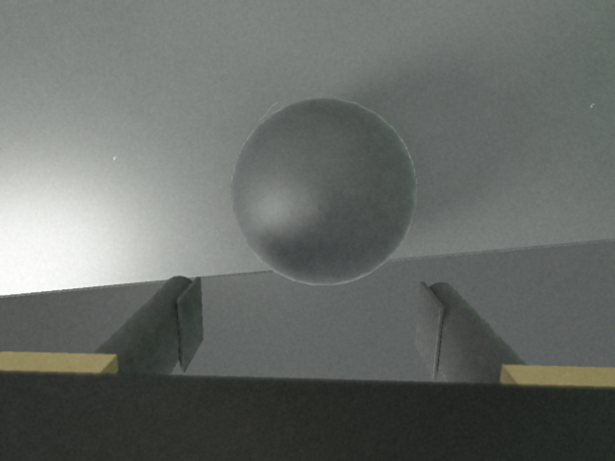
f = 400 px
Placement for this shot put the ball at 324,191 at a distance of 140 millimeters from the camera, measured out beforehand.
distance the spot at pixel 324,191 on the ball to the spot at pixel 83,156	157 millimeters
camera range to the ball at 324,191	140 millimeters
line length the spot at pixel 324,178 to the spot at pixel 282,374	1437 millimeters
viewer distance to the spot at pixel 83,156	223 millimeters
